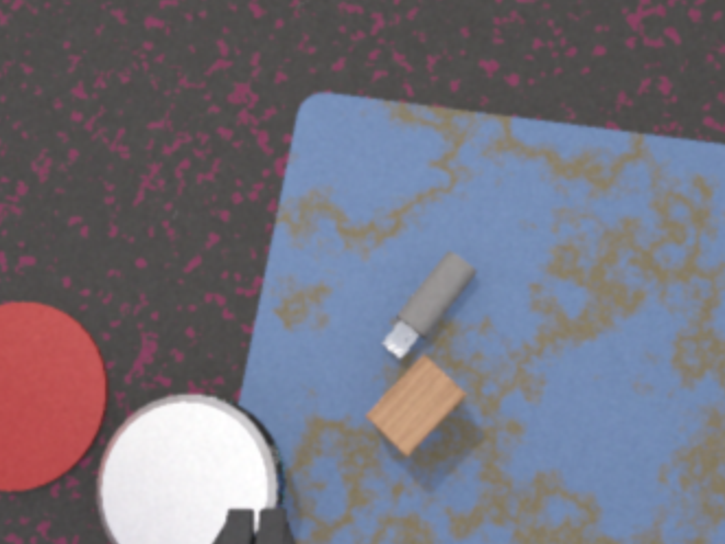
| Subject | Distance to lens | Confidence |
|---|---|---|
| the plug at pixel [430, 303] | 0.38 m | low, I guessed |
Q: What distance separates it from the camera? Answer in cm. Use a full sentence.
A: The plug at pixel [430, 303] sits 38.6 cm from the camera.
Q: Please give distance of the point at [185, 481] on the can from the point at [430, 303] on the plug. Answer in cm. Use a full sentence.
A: The Euclidean distance from the point at [185, 481] on the can to the point at [430, 303] on the plug measures 14.2 cm.
